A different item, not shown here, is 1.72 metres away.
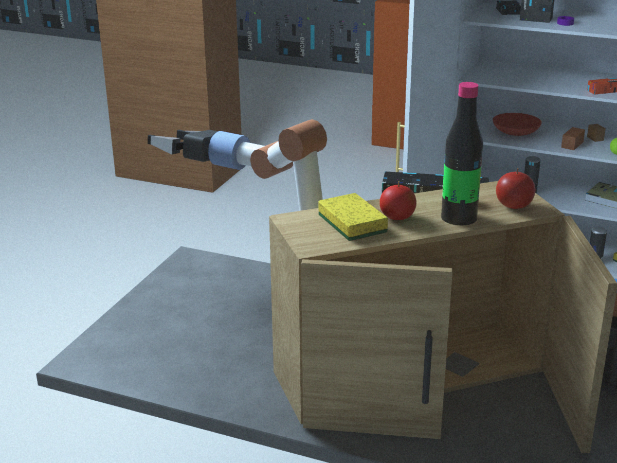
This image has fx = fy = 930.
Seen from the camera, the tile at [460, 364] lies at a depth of 1.7 metres.
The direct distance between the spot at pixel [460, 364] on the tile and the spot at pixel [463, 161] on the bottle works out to 0.42 metres.
